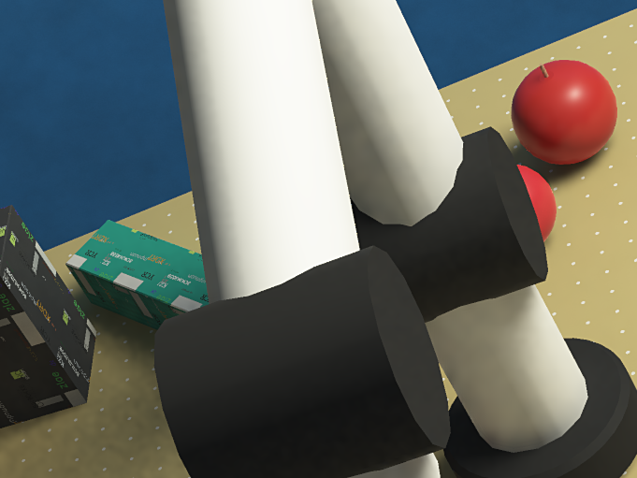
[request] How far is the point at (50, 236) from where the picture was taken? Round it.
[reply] approximately 2.3 m
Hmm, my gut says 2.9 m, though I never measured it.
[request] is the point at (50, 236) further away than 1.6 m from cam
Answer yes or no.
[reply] yes
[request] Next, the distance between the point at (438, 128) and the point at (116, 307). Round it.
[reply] approximately 0.5 m
